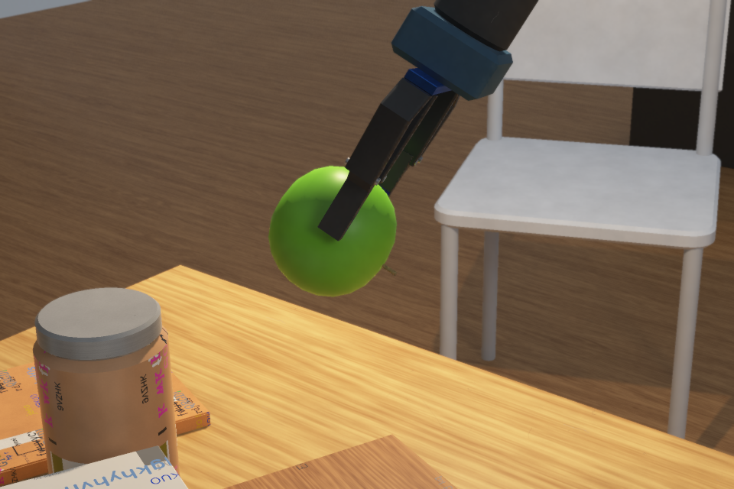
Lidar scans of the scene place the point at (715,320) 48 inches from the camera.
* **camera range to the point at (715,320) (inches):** 48
